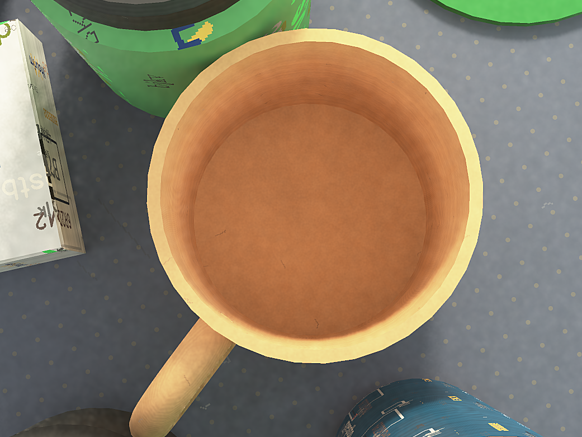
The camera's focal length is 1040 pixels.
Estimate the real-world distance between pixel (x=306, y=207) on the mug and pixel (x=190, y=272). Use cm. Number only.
6.4
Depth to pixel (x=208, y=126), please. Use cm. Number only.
27.4
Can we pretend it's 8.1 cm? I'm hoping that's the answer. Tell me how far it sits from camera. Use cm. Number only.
27.4
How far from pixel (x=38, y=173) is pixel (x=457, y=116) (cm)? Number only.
12
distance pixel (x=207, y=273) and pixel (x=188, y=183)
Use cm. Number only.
3.6
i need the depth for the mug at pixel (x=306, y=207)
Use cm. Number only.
31.3
